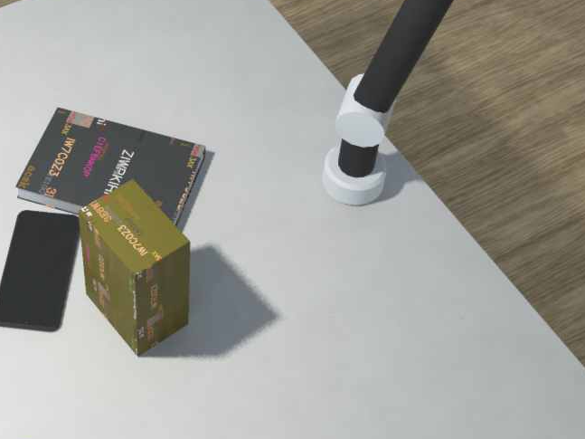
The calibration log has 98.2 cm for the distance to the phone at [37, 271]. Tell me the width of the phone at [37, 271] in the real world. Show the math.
Depth = 98.2 cm (your figure)
Opposite edges: (5, 264), (69, 277)
Apparent size = √((69 − 5)² + (277 − 264)²) = 65 px
Focal length ≈ 1230 px
Actual size = depth × apparent size / focal length = 98.2 × 65 / 1230 = 5.2 cm
